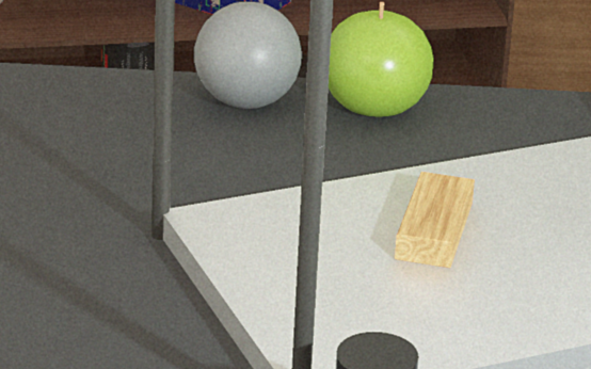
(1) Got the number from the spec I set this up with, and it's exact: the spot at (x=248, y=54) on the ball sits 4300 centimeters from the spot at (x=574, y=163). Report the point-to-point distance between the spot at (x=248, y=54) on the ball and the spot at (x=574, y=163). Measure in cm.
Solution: About 21 centimeters, going by the photo. Is 4300 centimeters a typo?
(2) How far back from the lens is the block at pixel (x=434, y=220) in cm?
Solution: about 133 centimeters
